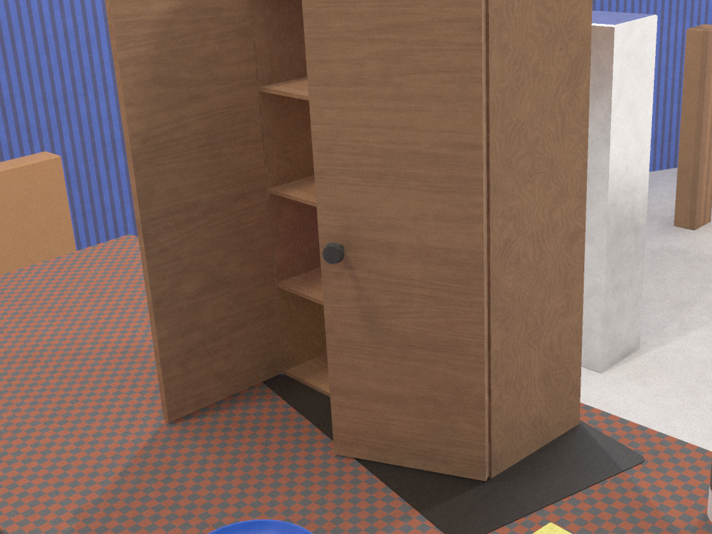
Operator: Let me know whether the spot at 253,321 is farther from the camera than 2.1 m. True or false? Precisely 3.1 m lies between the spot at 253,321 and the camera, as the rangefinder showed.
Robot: true
